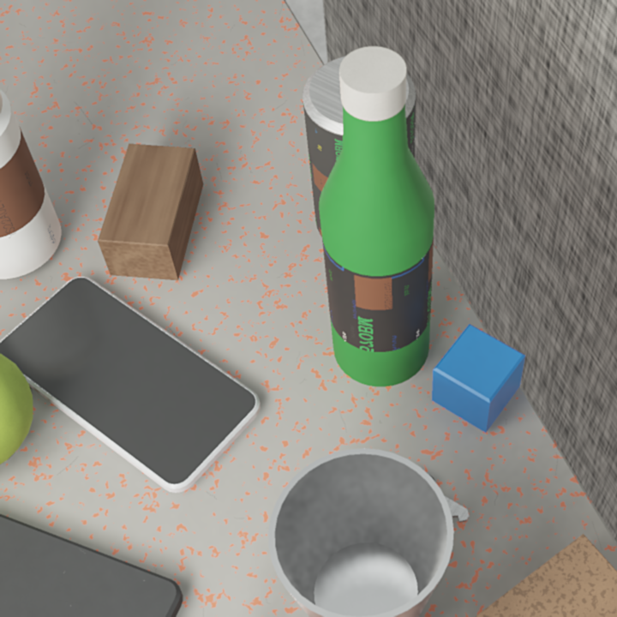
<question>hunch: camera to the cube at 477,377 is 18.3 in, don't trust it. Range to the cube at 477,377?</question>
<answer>24.4 in</answer>
